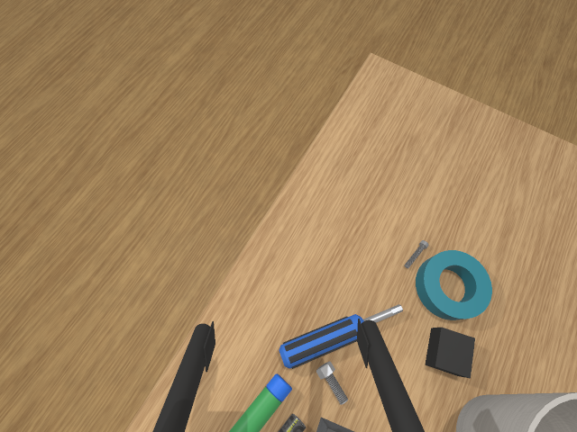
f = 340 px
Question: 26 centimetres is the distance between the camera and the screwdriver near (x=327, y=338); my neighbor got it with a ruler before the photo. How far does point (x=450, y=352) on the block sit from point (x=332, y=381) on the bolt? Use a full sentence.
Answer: A string stretched from point (x=332, y=381) on the bolt to point (x=450, y=352) on the block would measure 9 centimetres.

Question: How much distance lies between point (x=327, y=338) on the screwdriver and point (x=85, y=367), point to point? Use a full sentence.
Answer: Between point (x=327, y=338) on the screwdriver and point (x=85, y=367), the distance is 103 centimetres.

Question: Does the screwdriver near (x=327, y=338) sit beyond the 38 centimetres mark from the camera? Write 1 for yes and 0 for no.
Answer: 0

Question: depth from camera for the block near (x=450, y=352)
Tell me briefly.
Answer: The block near (x=450, y=352) sits 26 centimetres from the camera.

